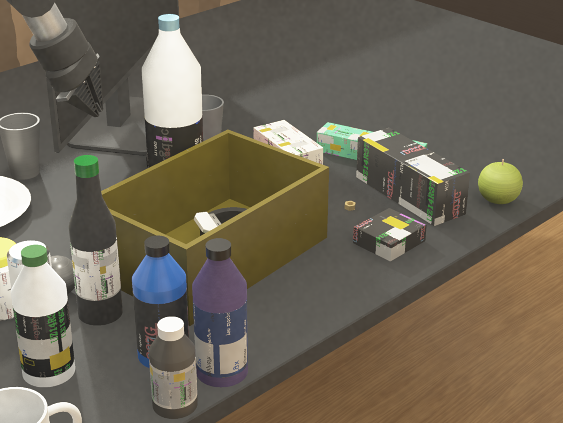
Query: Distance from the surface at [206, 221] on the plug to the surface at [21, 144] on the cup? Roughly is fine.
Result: 0.4 m
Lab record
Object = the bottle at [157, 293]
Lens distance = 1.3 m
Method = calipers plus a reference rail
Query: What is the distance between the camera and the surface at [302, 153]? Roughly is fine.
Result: 1.7 m
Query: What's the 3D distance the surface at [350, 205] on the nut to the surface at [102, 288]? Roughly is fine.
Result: 0.5 m
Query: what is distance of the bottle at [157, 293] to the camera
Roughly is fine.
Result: 1.3 m
